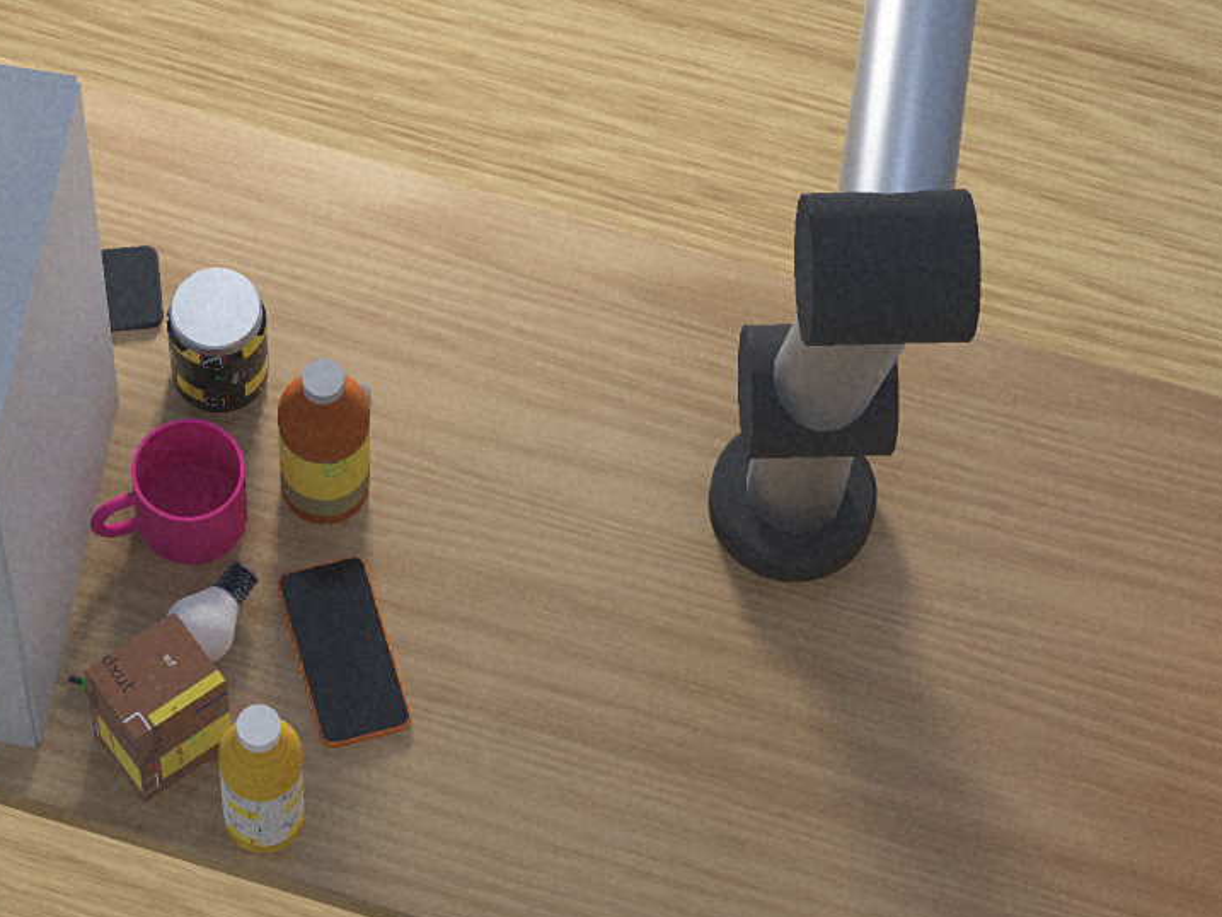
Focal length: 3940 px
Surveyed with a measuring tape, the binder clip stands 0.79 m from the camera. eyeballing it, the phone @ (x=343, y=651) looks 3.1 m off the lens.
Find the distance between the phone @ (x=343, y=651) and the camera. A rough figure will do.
The phone @ (x=343, y=651) is at a depth of 2.9 m.
